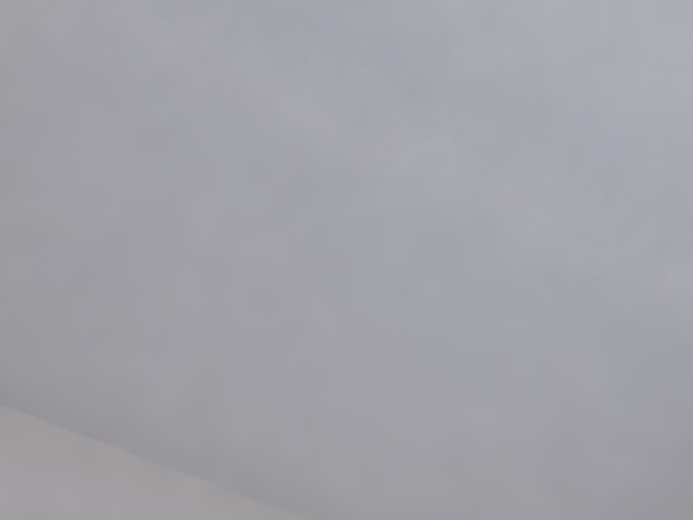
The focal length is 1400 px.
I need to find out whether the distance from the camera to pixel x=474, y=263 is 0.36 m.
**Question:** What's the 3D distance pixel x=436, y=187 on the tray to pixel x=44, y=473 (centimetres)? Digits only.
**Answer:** 8.5

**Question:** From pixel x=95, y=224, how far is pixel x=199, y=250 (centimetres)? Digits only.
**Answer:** 1.7

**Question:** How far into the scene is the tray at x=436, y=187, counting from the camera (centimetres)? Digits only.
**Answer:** 22.2

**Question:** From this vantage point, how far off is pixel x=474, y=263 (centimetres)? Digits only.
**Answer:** 23.1

